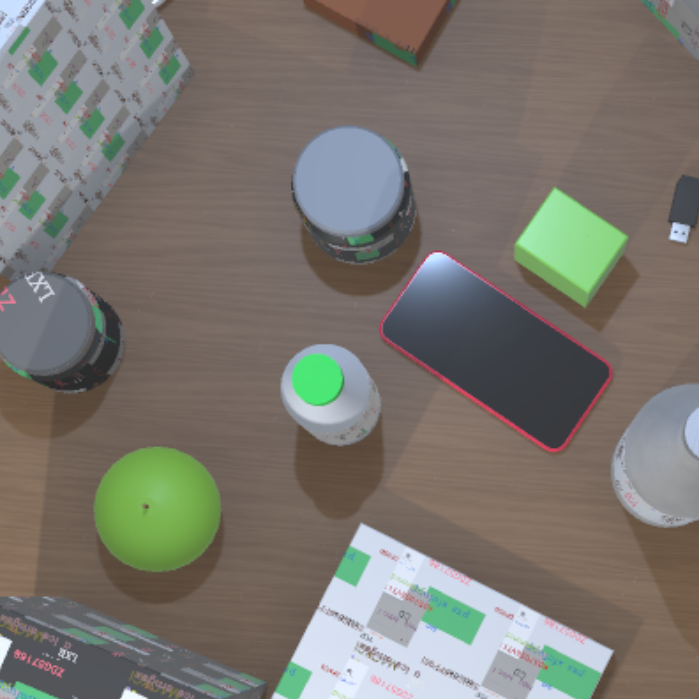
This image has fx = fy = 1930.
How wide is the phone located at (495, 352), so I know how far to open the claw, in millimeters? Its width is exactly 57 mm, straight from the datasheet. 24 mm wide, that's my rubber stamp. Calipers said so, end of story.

57 mm.

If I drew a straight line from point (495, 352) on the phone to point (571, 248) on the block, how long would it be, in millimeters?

~76 mm.

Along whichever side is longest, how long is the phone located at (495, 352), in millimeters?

~119 mm.

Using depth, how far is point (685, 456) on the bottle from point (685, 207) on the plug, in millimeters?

~255 mm.

